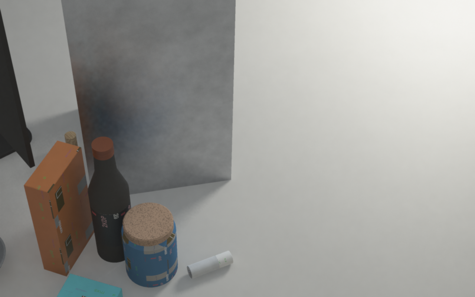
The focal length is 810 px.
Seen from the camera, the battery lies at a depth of 1.241 m.
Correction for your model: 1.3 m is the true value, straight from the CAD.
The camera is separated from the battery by 1.3 m.
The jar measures 0.082 m across.
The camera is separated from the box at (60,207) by 1.21 m.
